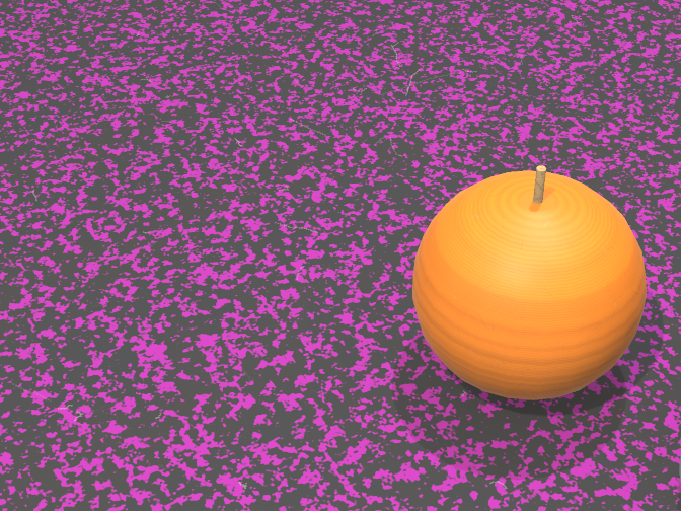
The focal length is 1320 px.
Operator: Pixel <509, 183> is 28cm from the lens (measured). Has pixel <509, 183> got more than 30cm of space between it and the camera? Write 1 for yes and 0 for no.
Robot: 0
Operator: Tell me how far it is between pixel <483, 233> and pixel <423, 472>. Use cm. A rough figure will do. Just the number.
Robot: 5
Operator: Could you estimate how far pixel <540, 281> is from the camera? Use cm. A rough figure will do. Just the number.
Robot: 26
